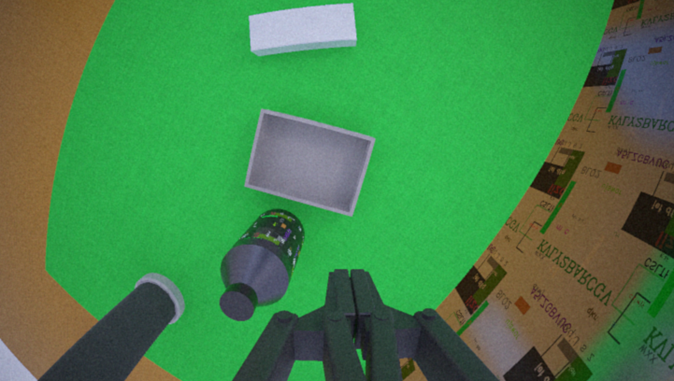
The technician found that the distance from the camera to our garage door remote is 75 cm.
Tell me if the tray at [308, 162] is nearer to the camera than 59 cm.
Yes

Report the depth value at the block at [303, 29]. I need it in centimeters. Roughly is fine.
Roughly 29 cm

